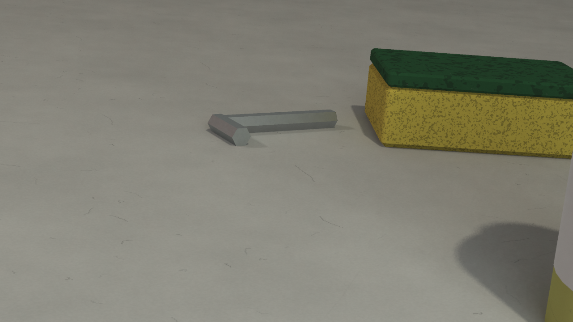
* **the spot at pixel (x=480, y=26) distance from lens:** 77.3 cm
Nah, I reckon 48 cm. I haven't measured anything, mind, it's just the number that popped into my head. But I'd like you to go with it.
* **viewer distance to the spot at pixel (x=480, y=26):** 77.3 cm
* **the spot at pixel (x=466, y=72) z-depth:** 39.1 cm
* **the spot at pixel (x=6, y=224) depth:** 27.3 cm
